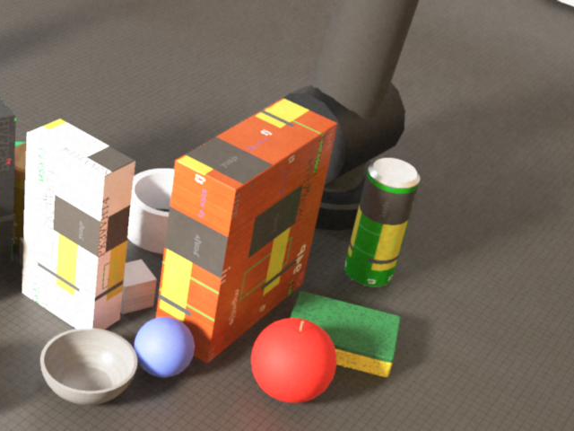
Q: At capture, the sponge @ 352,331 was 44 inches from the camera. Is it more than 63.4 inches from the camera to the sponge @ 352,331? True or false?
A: false
